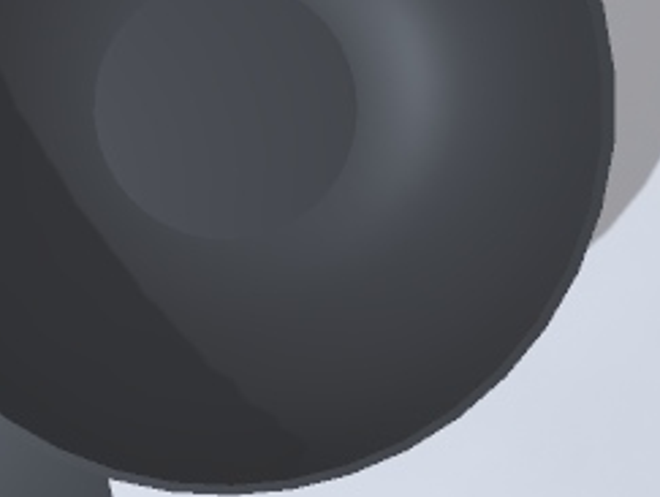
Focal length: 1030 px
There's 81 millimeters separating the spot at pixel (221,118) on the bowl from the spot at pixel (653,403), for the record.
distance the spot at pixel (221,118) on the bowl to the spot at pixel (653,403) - 81 millimeters
